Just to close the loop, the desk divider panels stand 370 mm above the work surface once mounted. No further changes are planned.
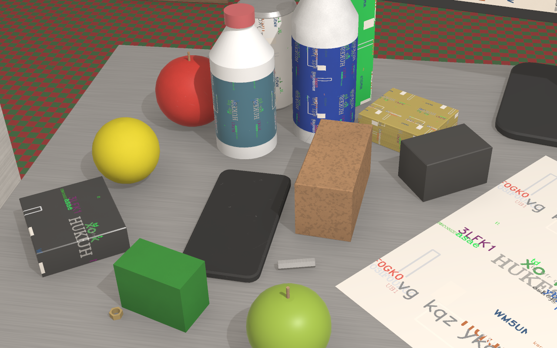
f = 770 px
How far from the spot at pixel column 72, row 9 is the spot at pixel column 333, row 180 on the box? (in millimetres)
3004
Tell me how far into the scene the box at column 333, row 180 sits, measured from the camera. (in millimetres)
681
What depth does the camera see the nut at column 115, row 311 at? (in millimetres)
637
